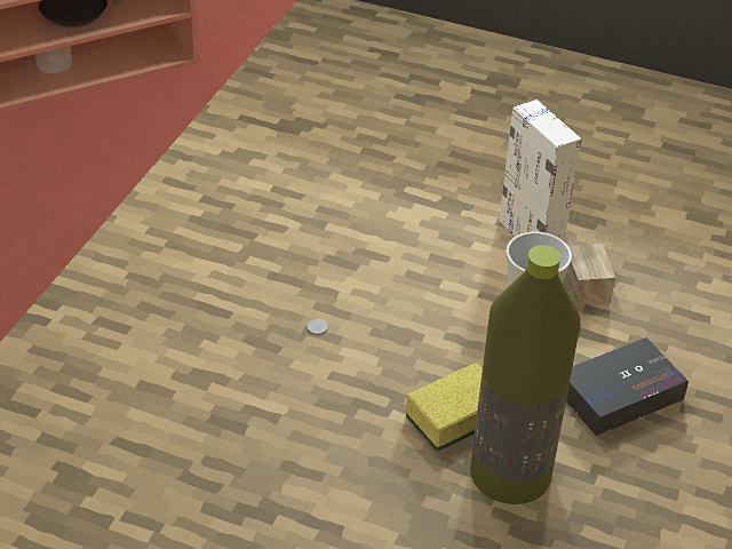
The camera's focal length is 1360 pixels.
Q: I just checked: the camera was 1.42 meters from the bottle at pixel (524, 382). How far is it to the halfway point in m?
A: 0.71 meters
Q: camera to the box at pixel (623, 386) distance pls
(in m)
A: 1.65 meters
